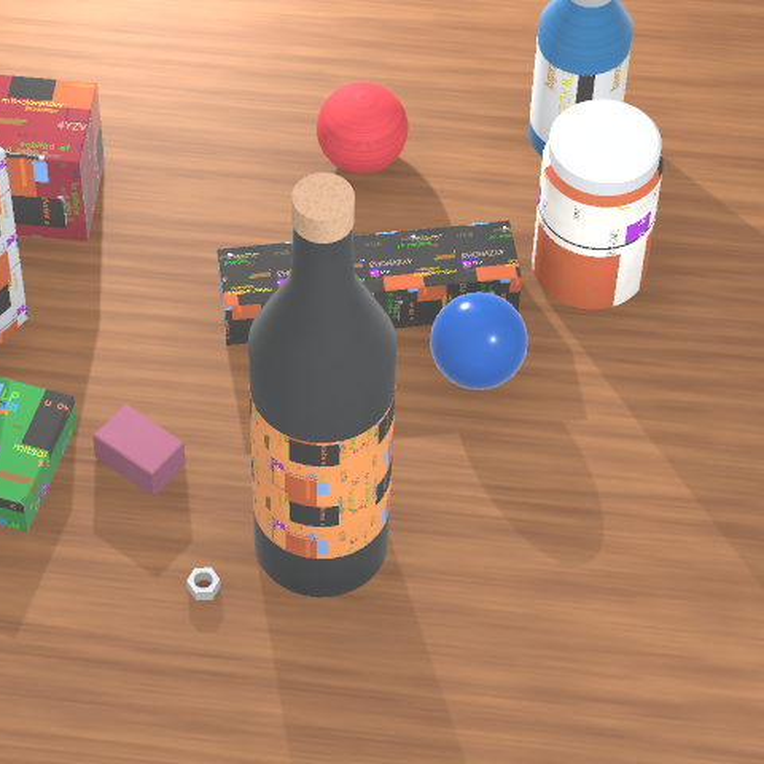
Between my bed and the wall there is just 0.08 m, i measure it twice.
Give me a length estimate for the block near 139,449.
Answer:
approximately 0.05 m
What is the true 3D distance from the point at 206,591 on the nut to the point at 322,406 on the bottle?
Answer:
approximately 0.18 m
